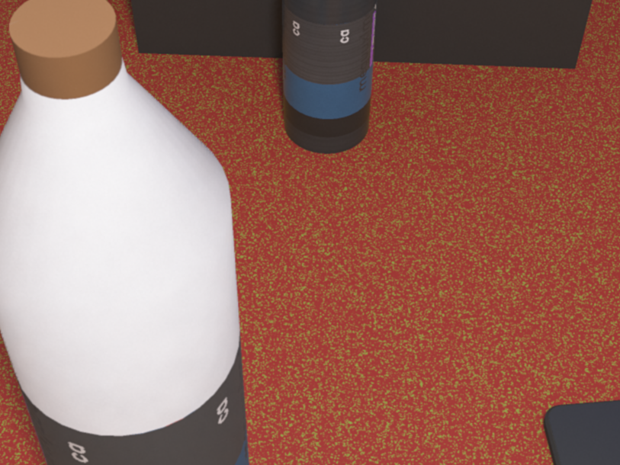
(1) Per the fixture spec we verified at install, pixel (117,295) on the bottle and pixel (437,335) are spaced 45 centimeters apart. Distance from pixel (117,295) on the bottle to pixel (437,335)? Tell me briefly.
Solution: 45 centimeters, as you mentioned.
